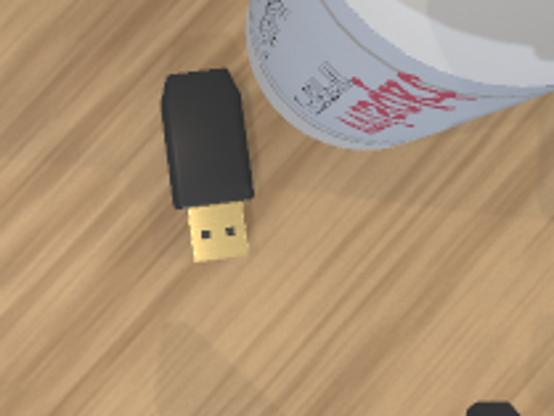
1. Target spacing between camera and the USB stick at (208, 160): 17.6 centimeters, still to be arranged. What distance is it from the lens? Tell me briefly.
18.6 centimeters.
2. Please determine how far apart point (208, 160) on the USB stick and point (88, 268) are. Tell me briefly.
approx 3.6 centimeters
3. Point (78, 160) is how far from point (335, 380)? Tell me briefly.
roughly 7.5 centimeters
